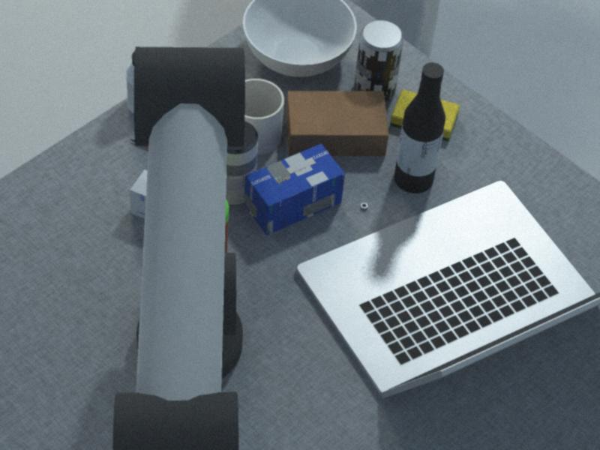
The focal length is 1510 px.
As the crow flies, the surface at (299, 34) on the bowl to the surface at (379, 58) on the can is 0.7 ft.
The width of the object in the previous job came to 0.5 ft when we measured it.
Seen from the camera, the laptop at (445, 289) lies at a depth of 7 ft.
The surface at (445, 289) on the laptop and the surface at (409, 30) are 4.5 ft apart.
